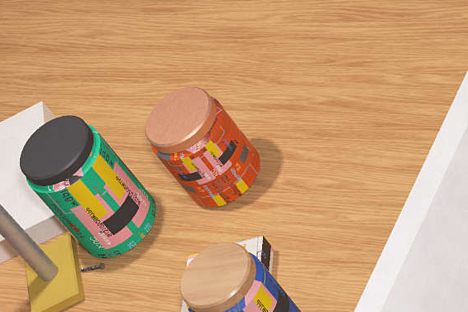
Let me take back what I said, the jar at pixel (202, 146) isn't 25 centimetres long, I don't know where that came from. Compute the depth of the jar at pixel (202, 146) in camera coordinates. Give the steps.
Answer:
Actual span: about 12.7 cm
Endpoints: (163, 98), (241, 195)
Span in pixels = sqrt((241 - 163)^2 + (195 - 98)^2) = 124 px
Focal length: about 2420 px
Distance = focal length * actual span / span in pixels = 2420 * 12.7 / 124 = 247.9 cm
